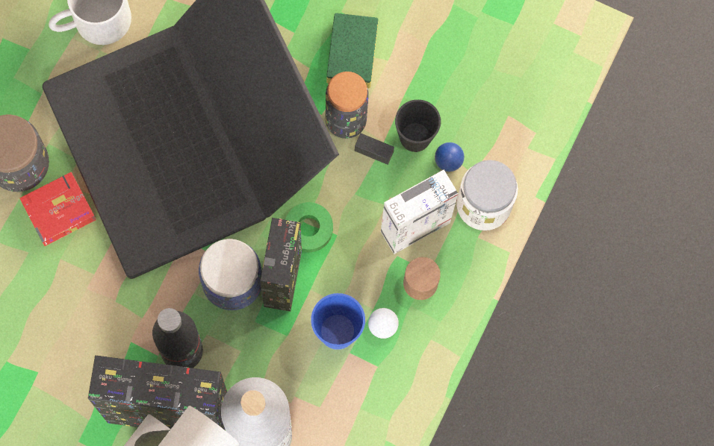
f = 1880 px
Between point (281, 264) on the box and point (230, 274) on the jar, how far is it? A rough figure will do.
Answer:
0.1 m.
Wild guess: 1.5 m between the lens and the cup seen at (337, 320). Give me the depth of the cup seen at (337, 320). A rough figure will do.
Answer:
2.7 m.
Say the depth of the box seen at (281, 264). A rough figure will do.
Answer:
2.5 m.
